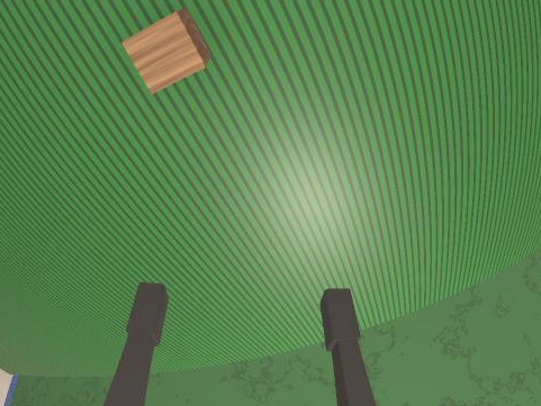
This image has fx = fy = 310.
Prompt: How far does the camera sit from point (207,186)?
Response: 265 millimetres

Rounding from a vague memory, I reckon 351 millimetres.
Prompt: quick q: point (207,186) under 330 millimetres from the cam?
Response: yes

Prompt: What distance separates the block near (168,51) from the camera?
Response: 157 millimetres

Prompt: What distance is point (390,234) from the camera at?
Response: 324 millimetres

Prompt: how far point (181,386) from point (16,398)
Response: 684 millimetres

